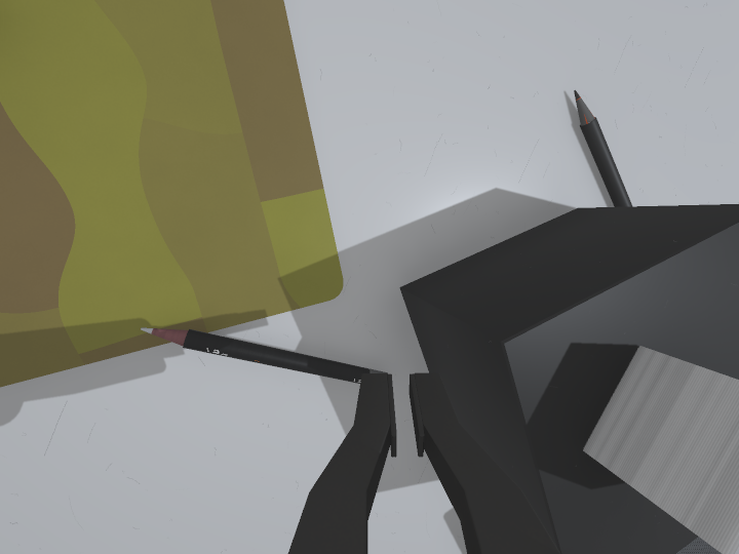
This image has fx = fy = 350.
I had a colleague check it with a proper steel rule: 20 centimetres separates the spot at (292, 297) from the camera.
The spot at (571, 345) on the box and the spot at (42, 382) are 24.4 centimetres apart.
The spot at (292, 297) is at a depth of 20 centimetres.
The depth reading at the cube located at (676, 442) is 11.8 centimetres.
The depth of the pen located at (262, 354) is 19.1 centimetres.
